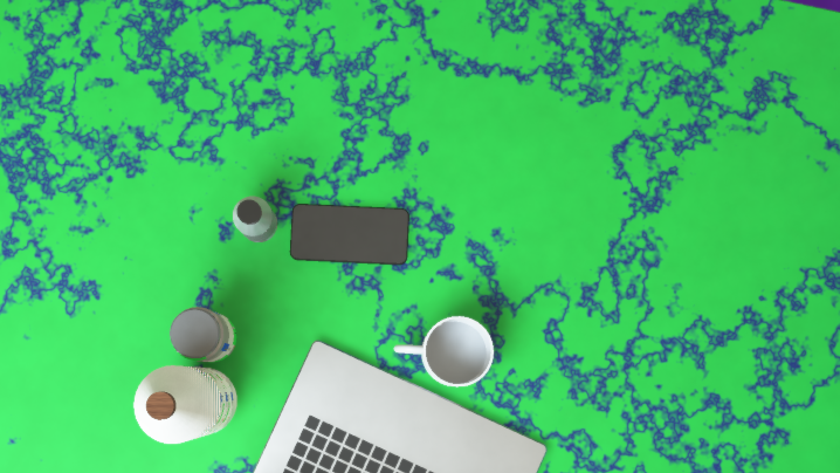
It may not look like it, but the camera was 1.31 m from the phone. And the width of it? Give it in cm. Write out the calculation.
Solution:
Depth ~ 131.0 cm (from the question)
Endpoints: (348, 261), (351, 206)
Apparent size = sqrt((351 - 348)**2 + (261 - 206)**2) = 55 px
Focal length ~ 1210 px
True size = depth * apparent size / focal length = 131.0 * 55 / 1210 = 6.0 cm
